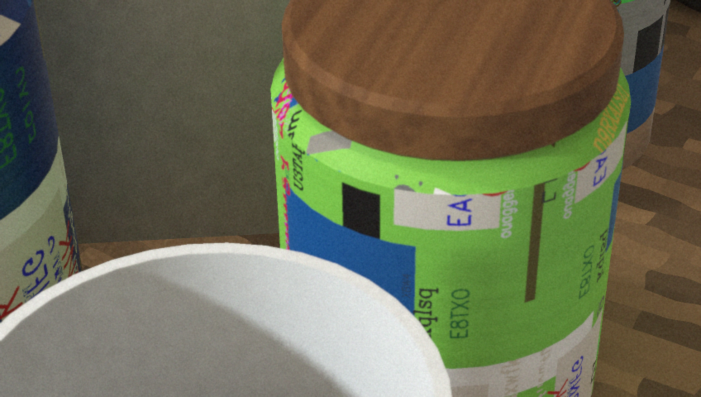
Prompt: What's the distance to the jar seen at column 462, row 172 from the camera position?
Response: ~29.7cm

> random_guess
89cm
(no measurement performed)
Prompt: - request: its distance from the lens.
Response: ~29.7cm

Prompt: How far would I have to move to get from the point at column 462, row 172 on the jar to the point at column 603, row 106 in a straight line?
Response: ~3.8cm

